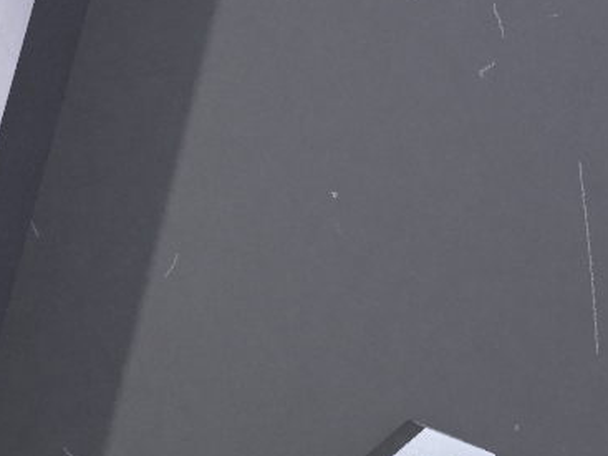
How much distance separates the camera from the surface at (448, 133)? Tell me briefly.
Estimated at 0.201 m.

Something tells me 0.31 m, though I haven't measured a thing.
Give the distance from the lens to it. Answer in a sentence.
I'd estimate 0.201 m.

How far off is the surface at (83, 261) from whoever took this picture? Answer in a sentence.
I'd say 0.188 m.

